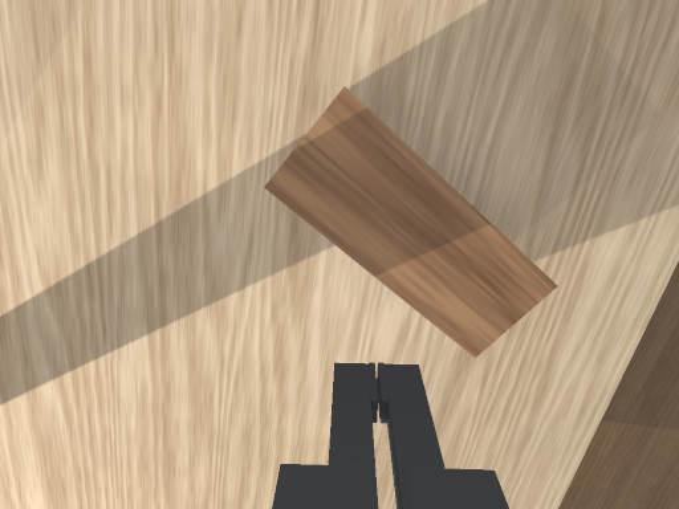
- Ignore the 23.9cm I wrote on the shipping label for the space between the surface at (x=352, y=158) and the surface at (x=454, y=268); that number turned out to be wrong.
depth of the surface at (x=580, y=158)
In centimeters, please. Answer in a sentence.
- The surface at (x=580, y=158) sits 24.9cm from the camera.
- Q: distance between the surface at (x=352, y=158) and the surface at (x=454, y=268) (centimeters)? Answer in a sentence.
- The straight-line distance between the surface at (x=352, y=158) and the surface at (x=454, y=268) is 7.4cm.
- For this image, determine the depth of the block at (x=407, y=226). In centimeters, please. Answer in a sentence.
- The block at (x=407, y=226) has a depth from the camera of 18.8cm.
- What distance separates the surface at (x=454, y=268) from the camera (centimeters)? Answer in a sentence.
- The distance from the camera to the surface at (x=454, y=268) is 19.6cm.
